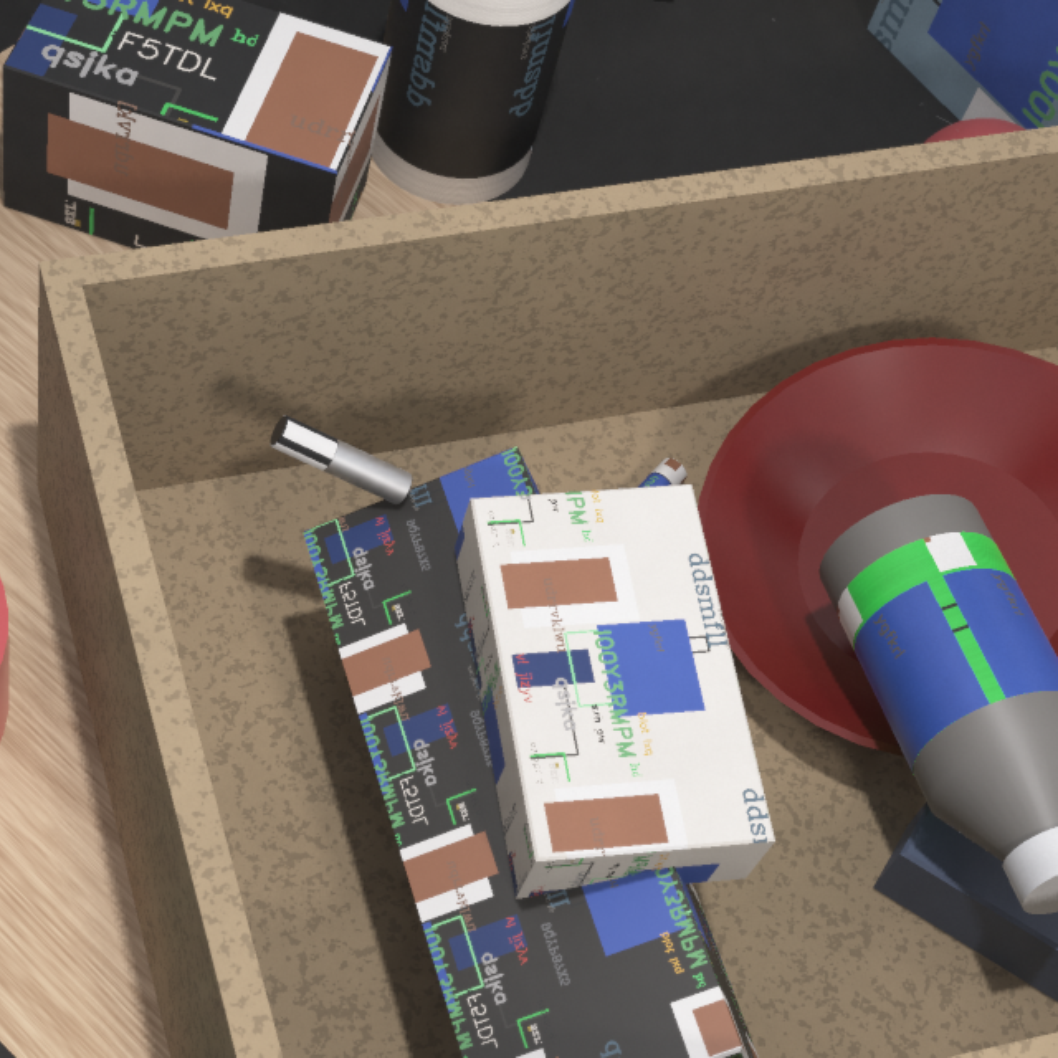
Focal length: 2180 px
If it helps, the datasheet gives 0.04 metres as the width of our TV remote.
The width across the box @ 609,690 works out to 0.07 metres.
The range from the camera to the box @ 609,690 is 0.6 metres.
